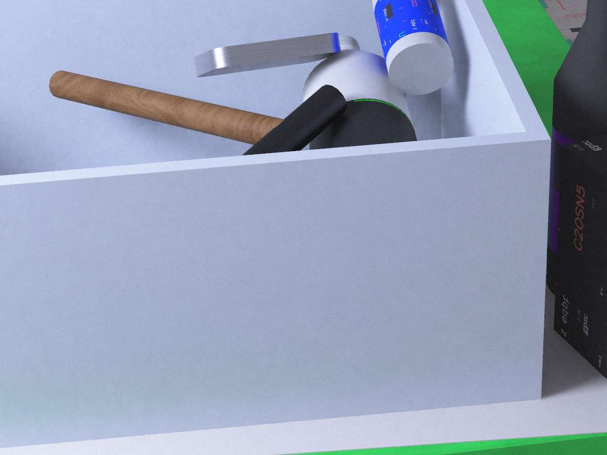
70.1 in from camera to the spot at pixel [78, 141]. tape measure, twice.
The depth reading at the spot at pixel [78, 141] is 70.1 in.
